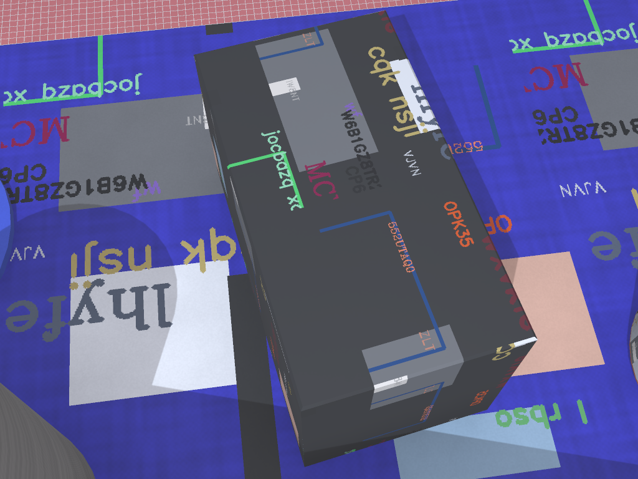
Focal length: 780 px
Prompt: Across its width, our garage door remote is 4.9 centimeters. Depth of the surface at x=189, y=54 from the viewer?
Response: 35 centimeters

